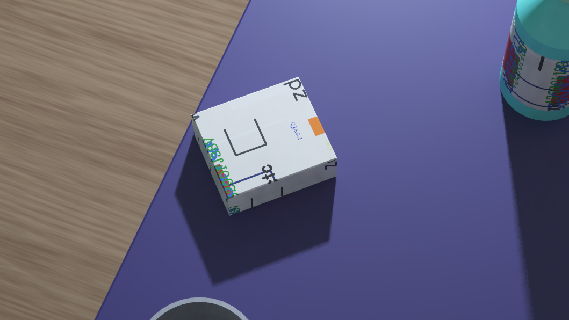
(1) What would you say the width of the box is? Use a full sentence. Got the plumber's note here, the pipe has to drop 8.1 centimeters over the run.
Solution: The width of the box is 8.4 centimeters.
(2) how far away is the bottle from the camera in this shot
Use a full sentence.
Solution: Along the camera's viewing axis, the bottle is 99.4 centimeters out.
